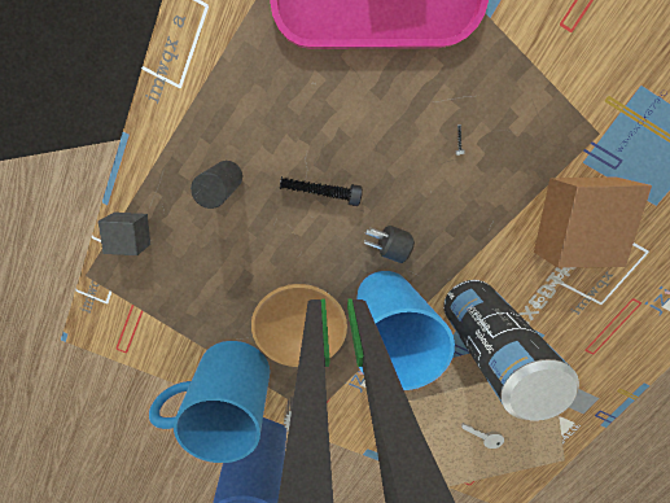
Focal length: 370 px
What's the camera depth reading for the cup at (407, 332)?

~36 cm

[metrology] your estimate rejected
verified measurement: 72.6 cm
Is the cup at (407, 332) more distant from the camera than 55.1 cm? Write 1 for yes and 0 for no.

1

